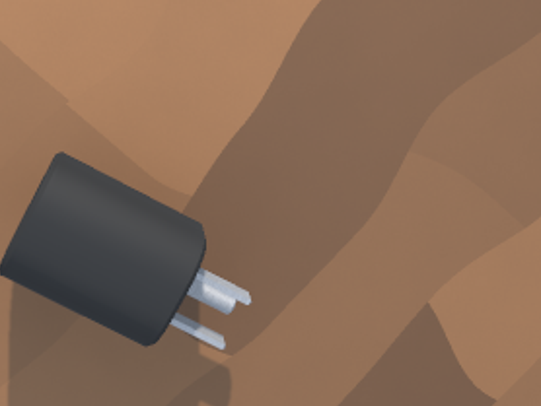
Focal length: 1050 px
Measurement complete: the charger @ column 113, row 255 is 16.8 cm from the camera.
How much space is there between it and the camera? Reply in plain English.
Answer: Depth: 16.8 cm.
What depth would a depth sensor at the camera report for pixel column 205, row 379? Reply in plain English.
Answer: 20.1 cm.
